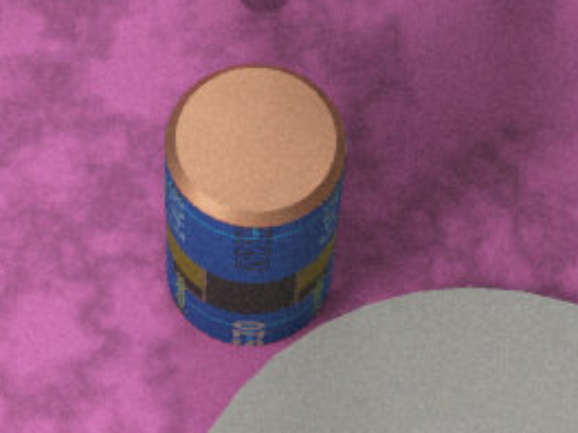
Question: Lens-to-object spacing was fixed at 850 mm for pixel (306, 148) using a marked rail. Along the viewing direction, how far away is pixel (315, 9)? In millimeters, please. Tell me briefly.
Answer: The depth is 991 mm.

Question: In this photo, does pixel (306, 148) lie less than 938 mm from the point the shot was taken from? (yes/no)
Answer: Yes.

